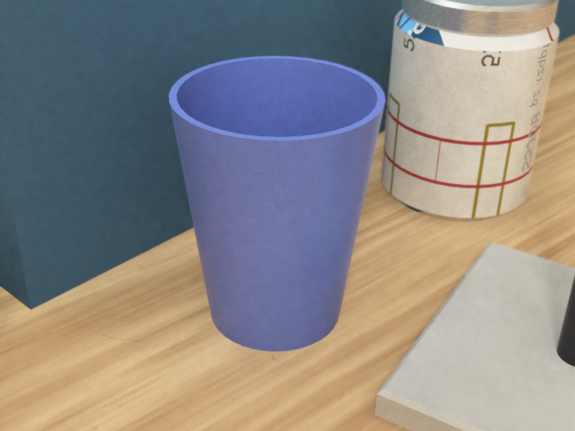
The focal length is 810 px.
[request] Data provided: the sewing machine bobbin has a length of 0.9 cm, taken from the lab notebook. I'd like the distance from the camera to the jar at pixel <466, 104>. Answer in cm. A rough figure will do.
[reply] 40 cm
